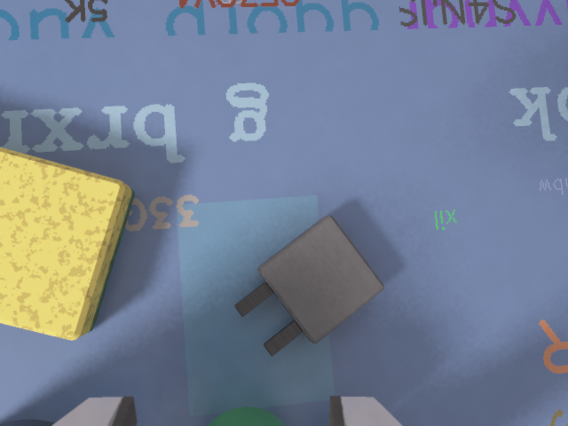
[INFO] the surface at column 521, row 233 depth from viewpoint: 9.9in
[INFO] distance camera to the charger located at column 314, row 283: 8.8in
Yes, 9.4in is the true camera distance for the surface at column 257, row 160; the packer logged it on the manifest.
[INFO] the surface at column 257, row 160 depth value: 9.4in
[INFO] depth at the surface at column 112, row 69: 9.2in
